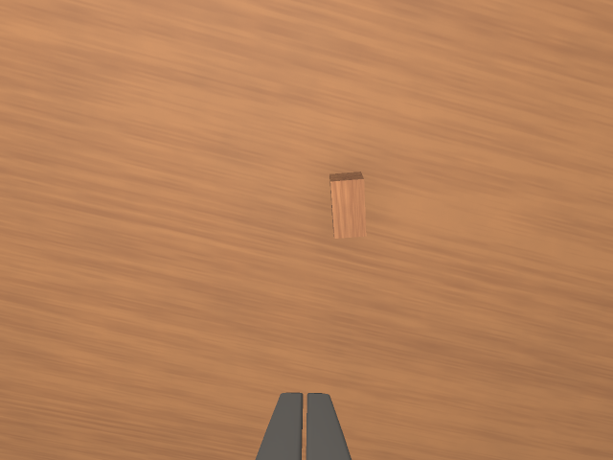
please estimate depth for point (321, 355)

46.8 cm

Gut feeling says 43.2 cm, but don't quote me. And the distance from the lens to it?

46.8 cm

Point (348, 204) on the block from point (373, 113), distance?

7.9 cm

